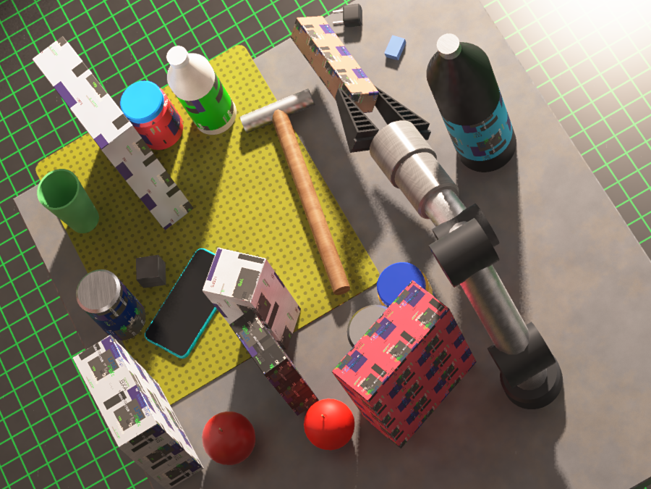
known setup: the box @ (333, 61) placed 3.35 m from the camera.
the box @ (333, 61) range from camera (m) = 3.35
